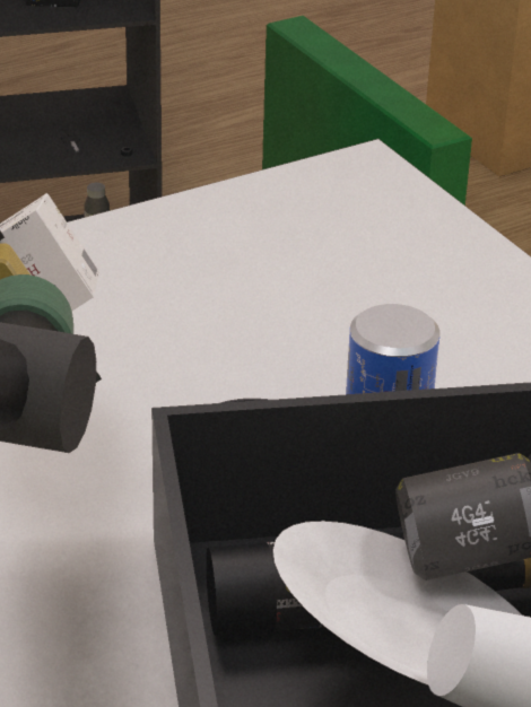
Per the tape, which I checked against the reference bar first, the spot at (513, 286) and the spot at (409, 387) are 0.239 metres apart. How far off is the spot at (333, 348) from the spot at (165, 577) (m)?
0.275 metres

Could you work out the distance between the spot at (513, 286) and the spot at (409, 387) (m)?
0.239 metres

